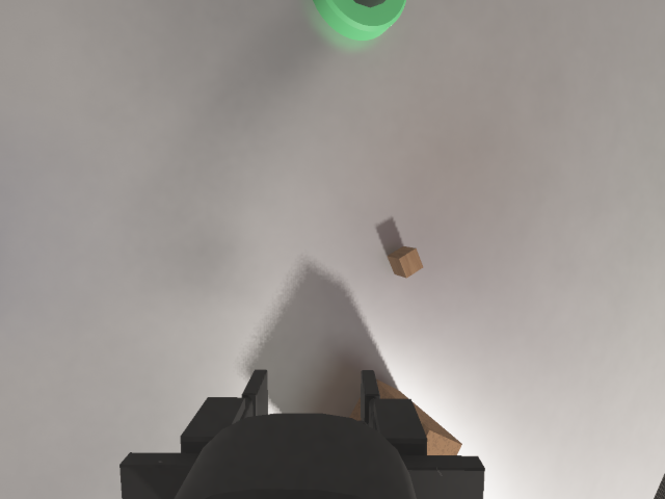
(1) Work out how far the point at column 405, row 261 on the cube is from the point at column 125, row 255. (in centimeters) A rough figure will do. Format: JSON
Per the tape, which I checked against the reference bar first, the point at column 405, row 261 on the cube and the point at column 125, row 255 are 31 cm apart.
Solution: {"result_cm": 31}
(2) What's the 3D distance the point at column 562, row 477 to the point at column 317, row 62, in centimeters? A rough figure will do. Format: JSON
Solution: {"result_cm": 84}
